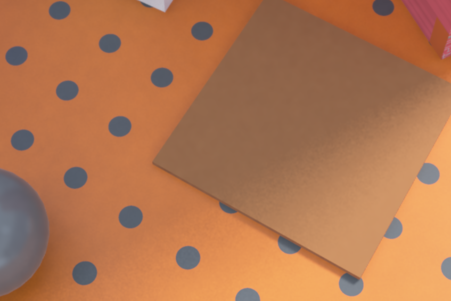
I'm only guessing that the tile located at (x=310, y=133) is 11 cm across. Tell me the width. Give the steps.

Distance from the camera: about 41.6 cm
Edge pixels: (212, 73), (411, 184)
Size in pixels = sqrt((411 - 212)^2 + (184 - 73)^2) = 228 px
Focal length: about 1140 px
Actual size = distance from the camera * size in pixels / focal length = 41.6 * 228 / 1140 = 8.3 cm
